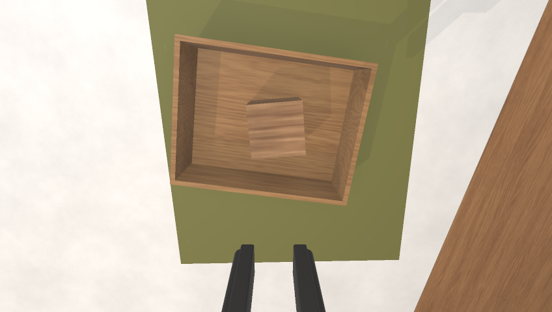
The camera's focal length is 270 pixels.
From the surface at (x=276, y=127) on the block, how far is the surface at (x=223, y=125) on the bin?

Roughly 7.2 centimeters.

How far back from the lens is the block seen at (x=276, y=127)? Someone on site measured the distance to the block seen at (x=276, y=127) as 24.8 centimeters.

24.8 centimeters.

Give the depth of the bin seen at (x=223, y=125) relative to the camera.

Roughly 29.9 centimeters.

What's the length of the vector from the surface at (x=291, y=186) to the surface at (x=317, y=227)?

Roughly 8.6 centimeters.

